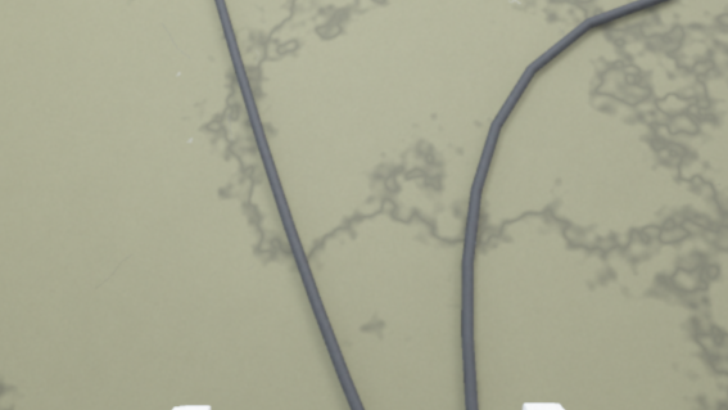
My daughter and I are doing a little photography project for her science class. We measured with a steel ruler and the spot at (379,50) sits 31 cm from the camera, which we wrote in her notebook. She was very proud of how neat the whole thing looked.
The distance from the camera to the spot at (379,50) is 31 cm.
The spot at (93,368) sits 27.6 cm from the camera.
